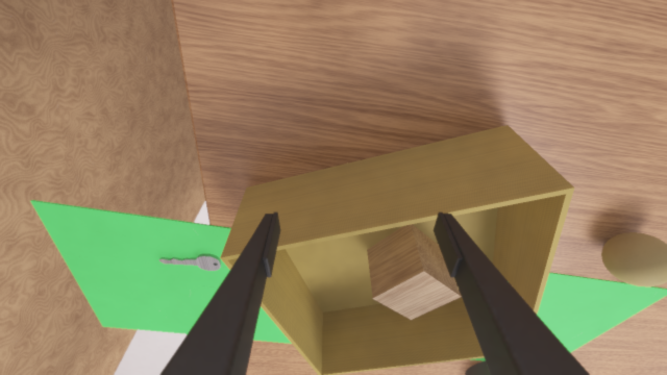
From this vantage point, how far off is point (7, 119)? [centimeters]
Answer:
Somewhere near 41.2 cm.
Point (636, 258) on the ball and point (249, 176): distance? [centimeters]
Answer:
29.9 cm or so.
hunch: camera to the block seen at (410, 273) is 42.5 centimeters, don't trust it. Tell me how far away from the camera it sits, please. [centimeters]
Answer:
It's 20.2 cm away.
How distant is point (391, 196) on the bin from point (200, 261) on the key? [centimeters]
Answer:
~19.3 cm
